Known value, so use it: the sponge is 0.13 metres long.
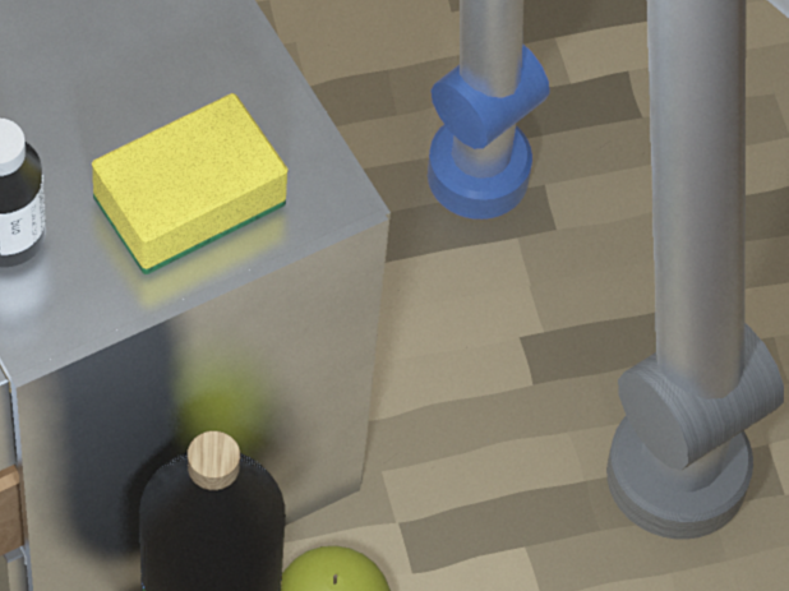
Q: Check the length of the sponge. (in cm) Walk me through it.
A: Physical span ≈ 13.0 cm (as stated)
There's nothing to calculate: the length is 13.0 cm.
